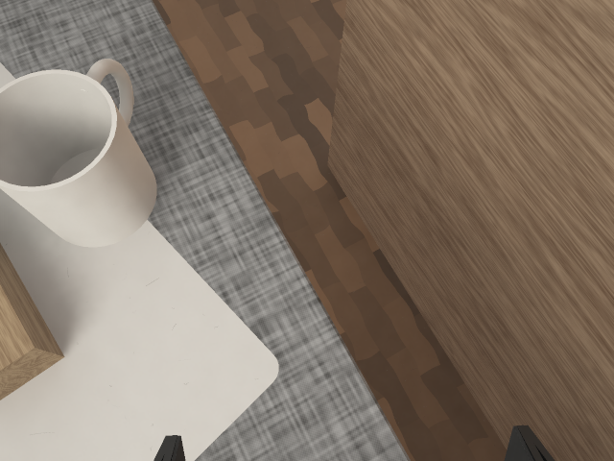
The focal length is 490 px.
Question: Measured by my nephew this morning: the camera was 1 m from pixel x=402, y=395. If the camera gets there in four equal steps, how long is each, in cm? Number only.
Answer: 25

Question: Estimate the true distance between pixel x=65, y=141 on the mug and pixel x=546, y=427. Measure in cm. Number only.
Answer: 78.3

